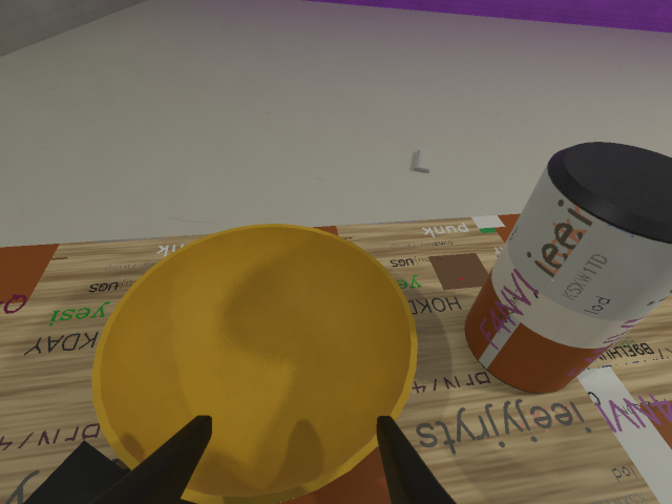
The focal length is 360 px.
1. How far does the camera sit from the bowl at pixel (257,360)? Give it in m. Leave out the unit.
0.2
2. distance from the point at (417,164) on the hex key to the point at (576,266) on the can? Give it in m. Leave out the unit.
0.25
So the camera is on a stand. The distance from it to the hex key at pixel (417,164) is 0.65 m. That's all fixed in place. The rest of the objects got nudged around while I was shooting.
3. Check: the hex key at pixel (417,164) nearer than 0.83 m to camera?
yes
